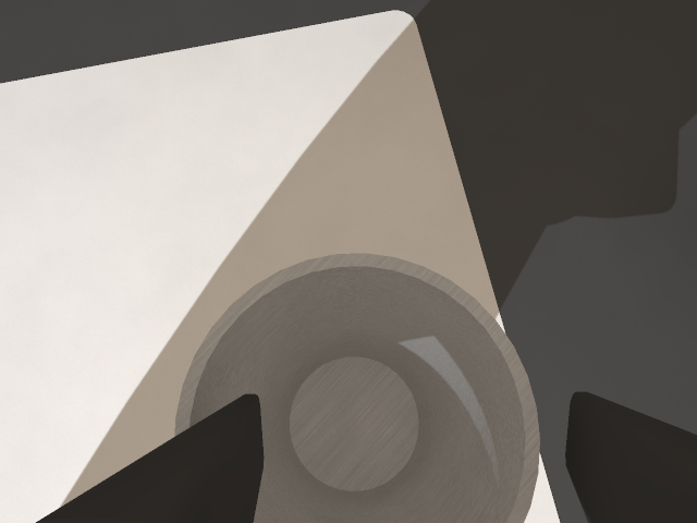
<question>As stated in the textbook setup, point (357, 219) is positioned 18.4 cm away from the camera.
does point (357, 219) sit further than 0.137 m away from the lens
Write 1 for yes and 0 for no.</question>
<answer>1</answer>
